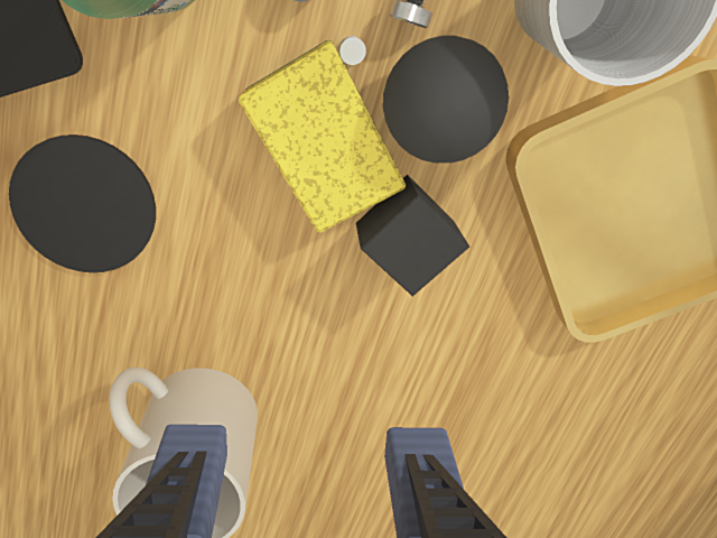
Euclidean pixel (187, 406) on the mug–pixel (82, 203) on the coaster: 146 millimeters
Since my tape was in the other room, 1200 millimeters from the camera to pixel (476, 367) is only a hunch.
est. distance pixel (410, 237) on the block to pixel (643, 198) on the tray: 160 millimeters
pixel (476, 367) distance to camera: 442 millimeters
